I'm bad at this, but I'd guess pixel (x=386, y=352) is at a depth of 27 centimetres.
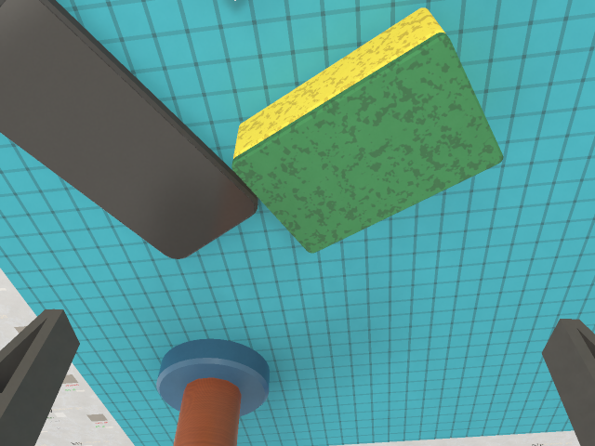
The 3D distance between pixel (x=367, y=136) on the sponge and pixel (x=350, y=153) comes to 1.1 centimetres.
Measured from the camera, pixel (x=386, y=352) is 37.5 centimetres away.
